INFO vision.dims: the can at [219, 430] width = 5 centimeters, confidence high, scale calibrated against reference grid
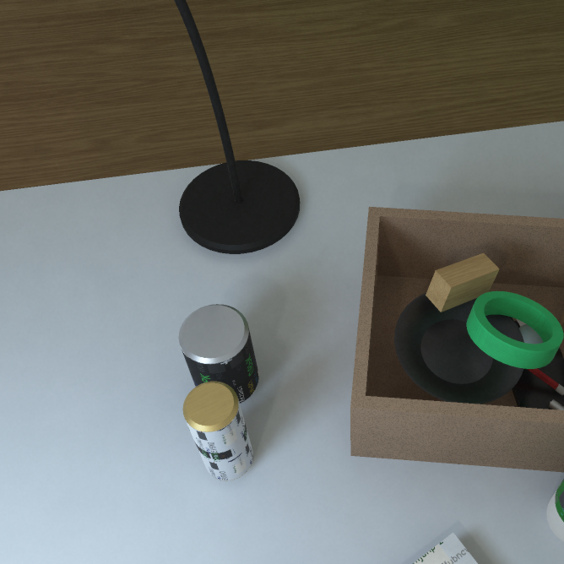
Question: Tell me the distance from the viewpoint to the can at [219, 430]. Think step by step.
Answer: Real size ≈ 5.0 cm (your figure)
Opposite edges: (195, 441), (243, 420)
Size in the image = √((243 - 195)² + (441 - 420)²) = 52 px
Focal length ≈ 730 px
Distance = focal length · real size / size in the image = 730 · 5.0 / 52 = 70.2 cm
